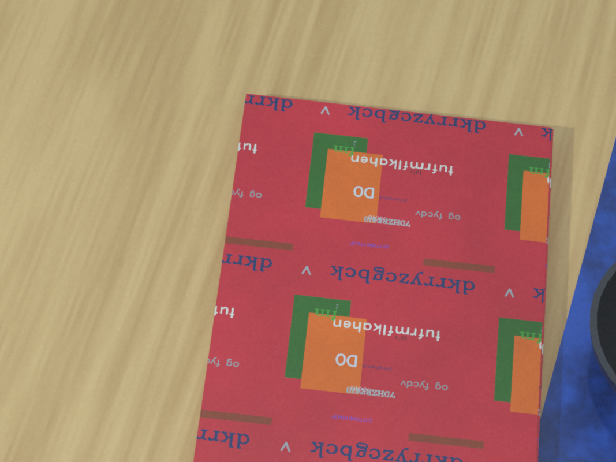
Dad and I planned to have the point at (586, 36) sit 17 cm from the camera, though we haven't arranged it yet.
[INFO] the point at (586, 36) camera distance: 112 cm
